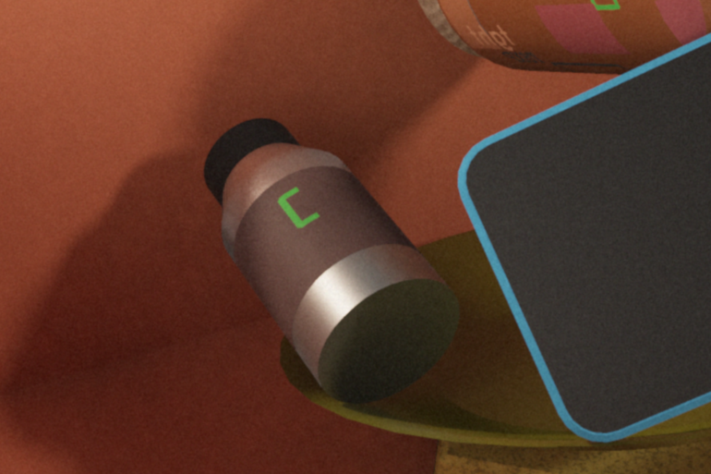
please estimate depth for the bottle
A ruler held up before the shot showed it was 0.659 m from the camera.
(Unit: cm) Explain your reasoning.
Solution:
Distance from the camera ≈ 65.9 cm (your figure)
No estimate is needed, so the answer is 65.9 cm.
